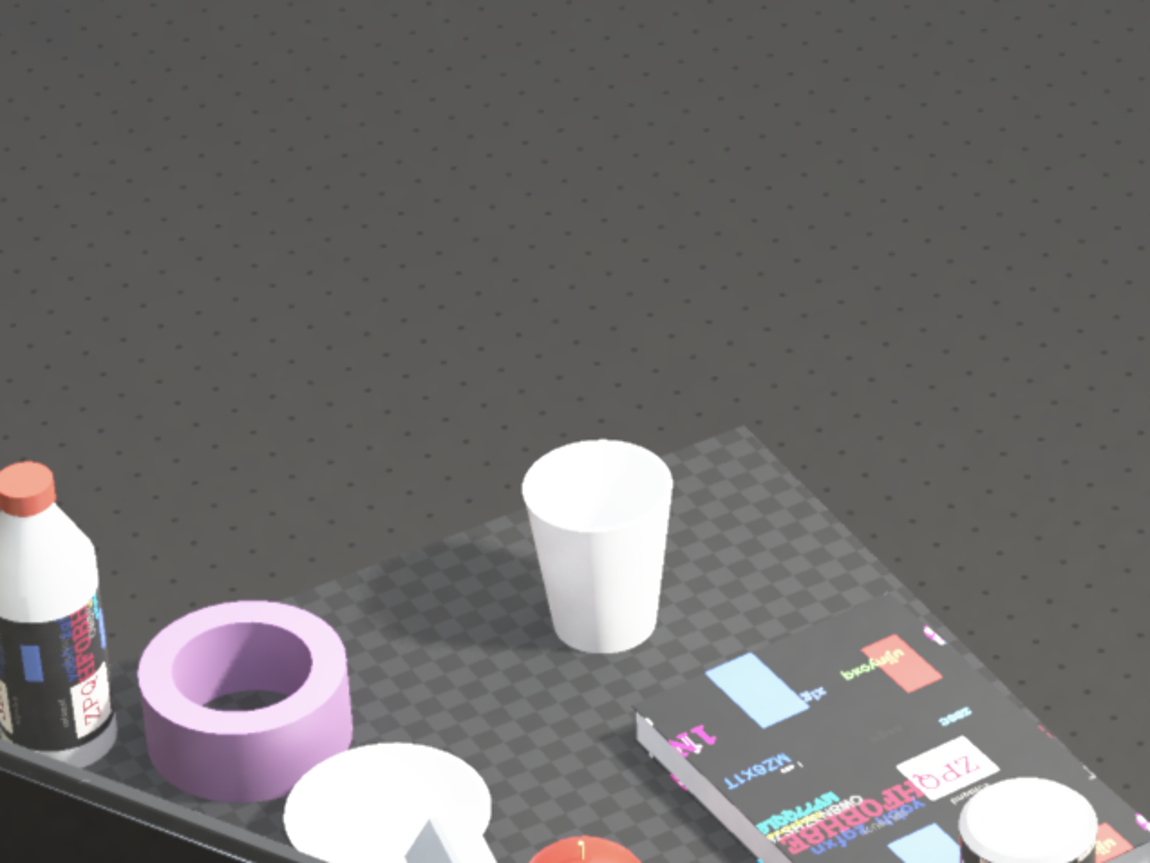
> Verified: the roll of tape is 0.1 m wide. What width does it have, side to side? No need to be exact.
The width of the roll of tape is 0.1 m.
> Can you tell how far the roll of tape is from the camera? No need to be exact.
In camera coordinates, the roll of tape has a depth of 2.6 m.
